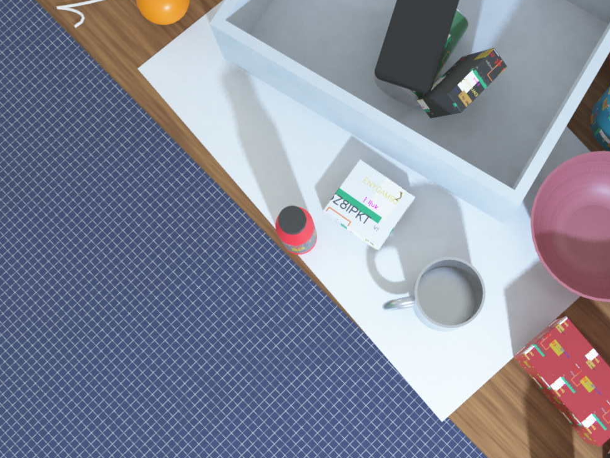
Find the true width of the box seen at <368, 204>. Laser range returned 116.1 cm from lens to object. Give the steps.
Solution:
Depth ≈ 116.1 cm (from the question)
Edges: (341, 185), (396, 224)
Apparent span = sqrt((396 - 341)^2 + (224 - 185)^2) = 67 px
Focal length ≈ 980 px
True span = depth * apparent span / focal length = 116.1 * 67 / 980 = 7.9 cm
